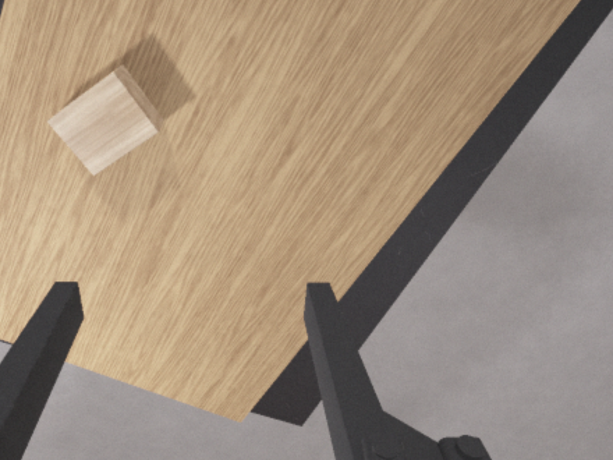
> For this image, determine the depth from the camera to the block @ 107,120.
31 cm
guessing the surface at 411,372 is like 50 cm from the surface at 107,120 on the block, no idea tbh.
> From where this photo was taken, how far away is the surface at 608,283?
149 cm
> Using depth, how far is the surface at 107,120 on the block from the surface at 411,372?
145 cm
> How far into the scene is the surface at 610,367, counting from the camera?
167 cm
